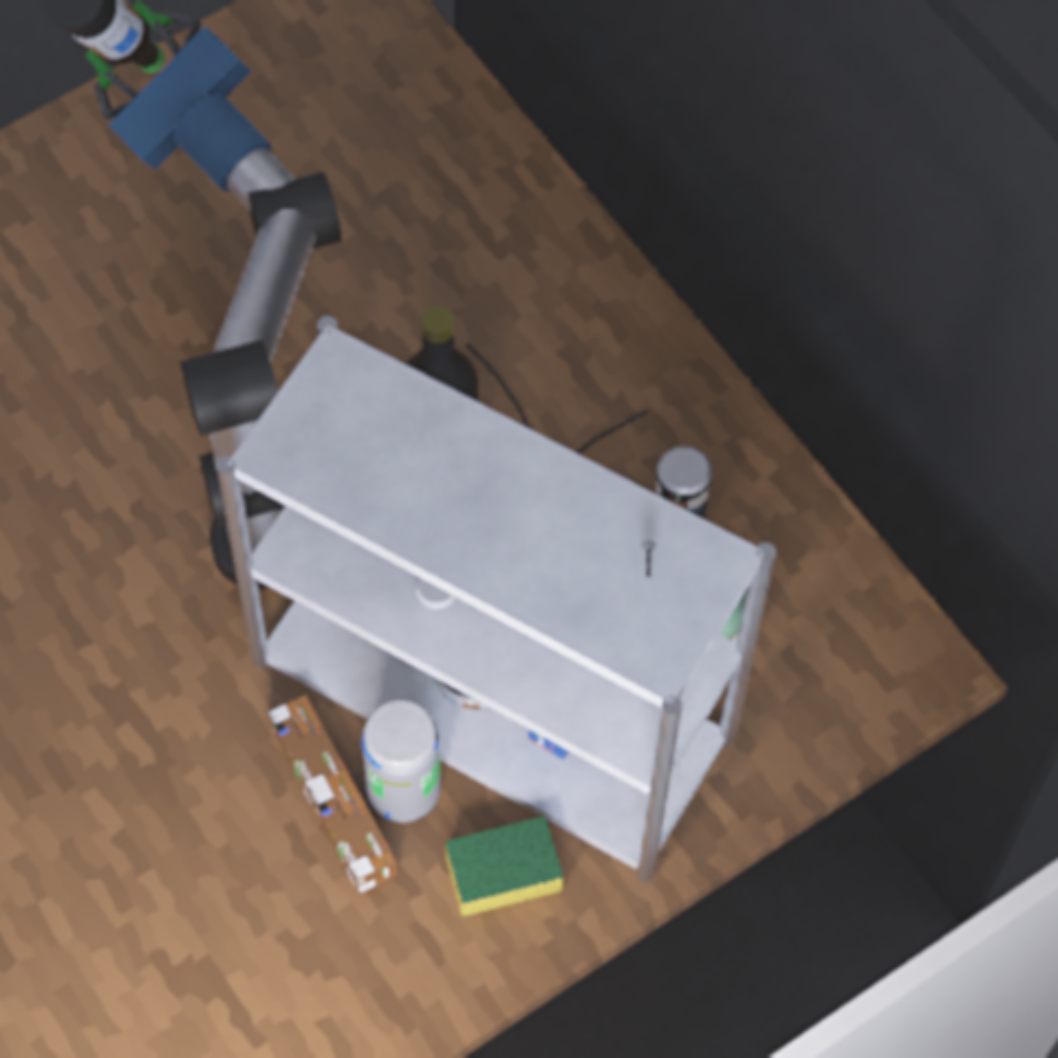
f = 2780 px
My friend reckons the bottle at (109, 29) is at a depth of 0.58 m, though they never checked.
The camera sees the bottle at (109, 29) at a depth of 2.73 m.
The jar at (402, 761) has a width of 0.07 m.
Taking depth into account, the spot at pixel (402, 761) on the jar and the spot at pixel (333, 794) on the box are 0.13 m apart.
